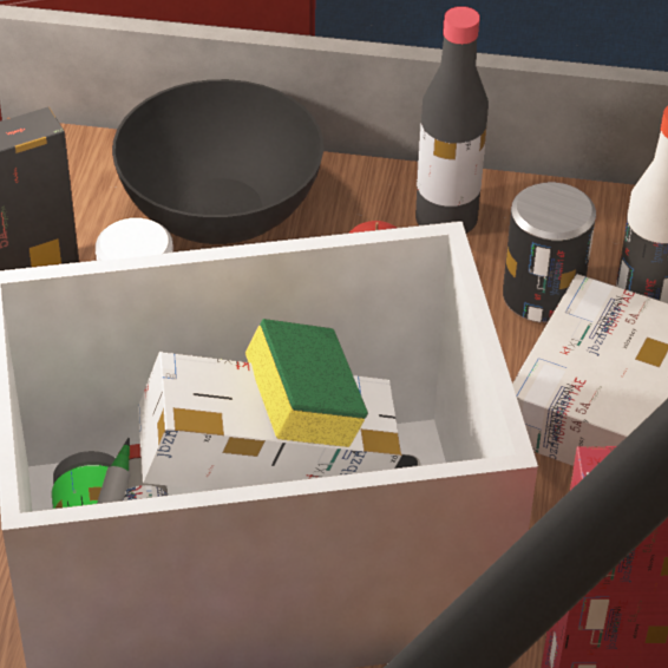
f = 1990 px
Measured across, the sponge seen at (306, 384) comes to 0.07 m.
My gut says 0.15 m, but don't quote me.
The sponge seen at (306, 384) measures 0.07 m across.
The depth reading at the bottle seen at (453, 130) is 1.79 m.
